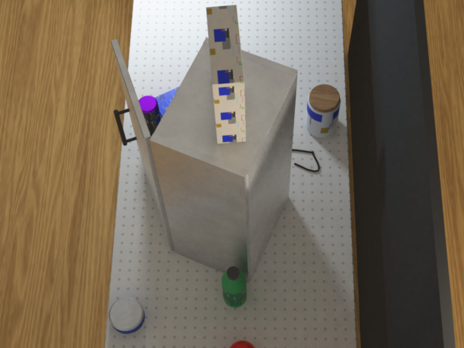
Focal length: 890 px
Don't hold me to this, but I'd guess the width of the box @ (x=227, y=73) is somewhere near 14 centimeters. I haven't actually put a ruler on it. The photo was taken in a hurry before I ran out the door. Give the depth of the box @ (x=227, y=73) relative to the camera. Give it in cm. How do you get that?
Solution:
Actual size ≈ 5.4 cm
Opposite edges: (211, 75), (243, 72)
Size in pixels = sqrt((243 - 211)^2 + (75 - 72)^2) = 32 px
Depth = focal length * actual size / size in pixels = 890 * 5.4 / 32 = 150.2 cm
